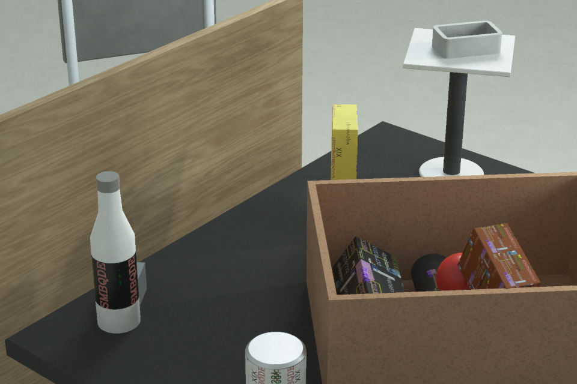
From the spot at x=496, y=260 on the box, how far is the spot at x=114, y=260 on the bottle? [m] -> 0.51 m
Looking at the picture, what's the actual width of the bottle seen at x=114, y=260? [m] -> 0.06 m
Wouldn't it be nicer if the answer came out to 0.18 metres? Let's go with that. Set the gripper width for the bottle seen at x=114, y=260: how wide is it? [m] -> 0.06 m
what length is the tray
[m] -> 0.11 m
